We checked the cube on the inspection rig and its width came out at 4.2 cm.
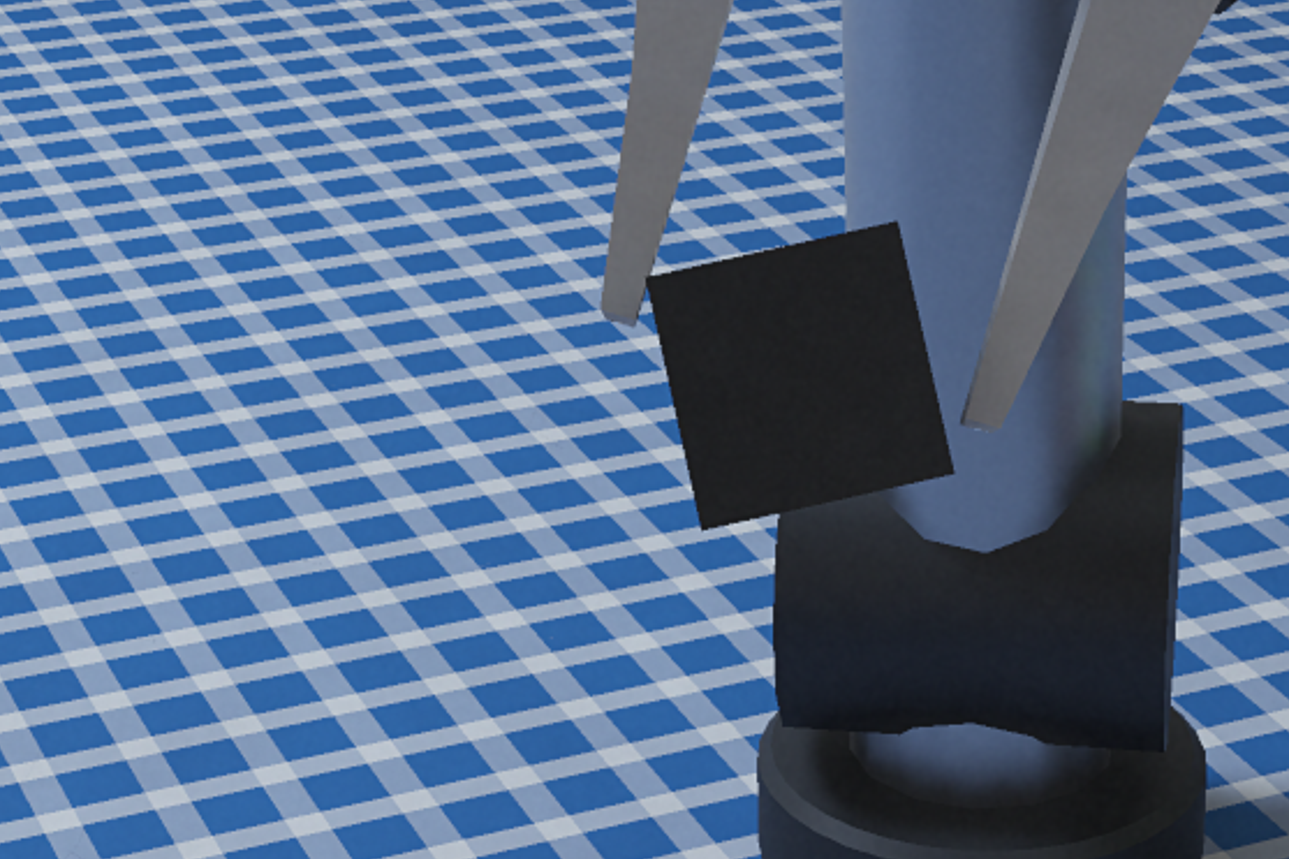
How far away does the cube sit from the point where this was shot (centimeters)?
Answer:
around 61.3 cm
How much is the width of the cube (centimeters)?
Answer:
4.2 cm
